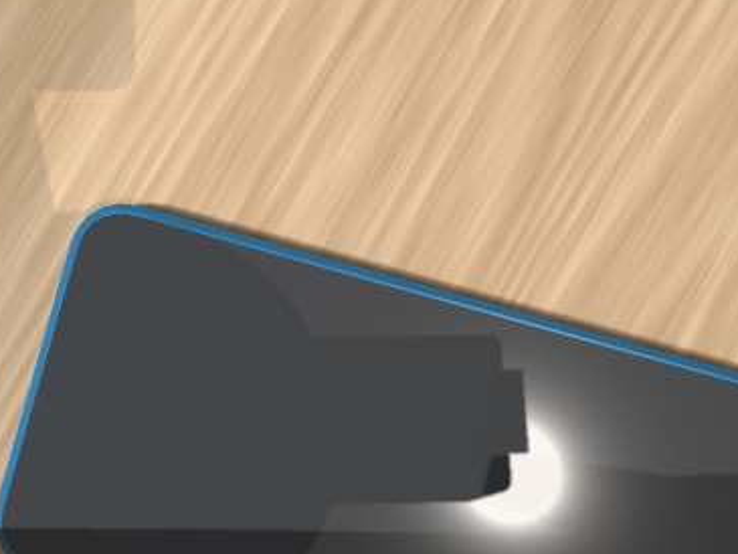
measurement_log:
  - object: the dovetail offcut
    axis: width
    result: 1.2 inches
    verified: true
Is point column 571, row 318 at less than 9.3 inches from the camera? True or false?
True.
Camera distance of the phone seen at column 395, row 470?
The phone seen at column 395, row 470 sits about 7.6 inches away.
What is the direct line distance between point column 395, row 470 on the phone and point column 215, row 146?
I'd say 2.9 inches.
